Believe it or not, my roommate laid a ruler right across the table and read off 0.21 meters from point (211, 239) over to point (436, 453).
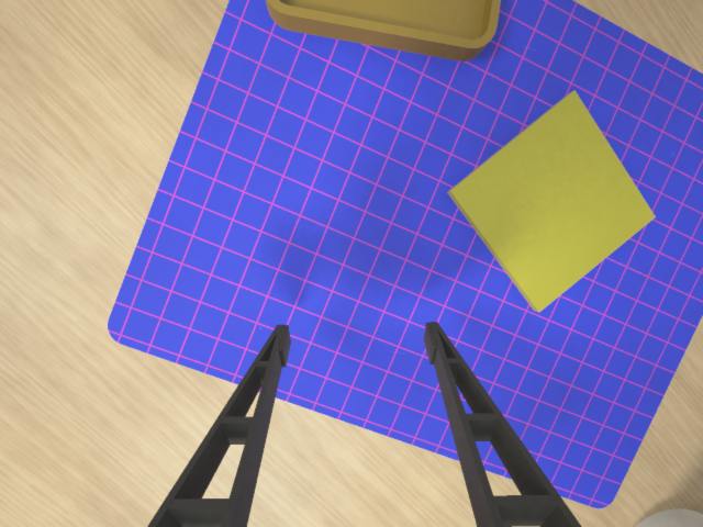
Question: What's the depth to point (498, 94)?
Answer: 0.197 meters

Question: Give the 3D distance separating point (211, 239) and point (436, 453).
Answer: 0.21 meters

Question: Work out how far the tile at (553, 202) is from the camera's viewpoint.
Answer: 0.201 meters

